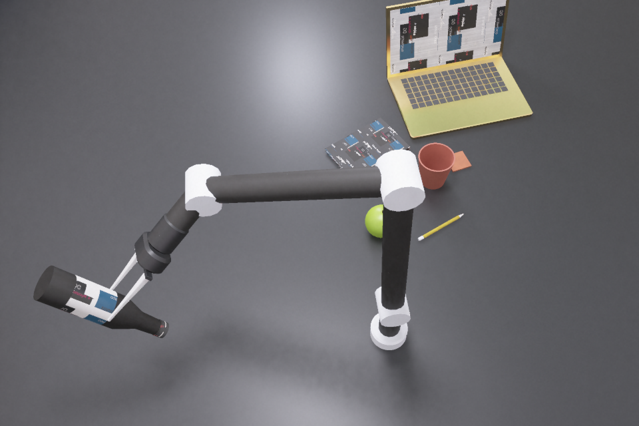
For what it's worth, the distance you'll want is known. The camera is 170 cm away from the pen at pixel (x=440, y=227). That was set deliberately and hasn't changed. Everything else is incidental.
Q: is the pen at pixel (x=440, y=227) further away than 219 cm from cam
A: no
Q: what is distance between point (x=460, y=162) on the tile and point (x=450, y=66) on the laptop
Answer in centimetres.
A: 38
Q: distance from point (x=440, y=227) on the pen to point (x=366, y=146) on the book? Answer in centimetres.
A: 34
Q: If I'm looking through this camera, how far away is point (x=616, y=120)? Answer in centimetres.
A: 190
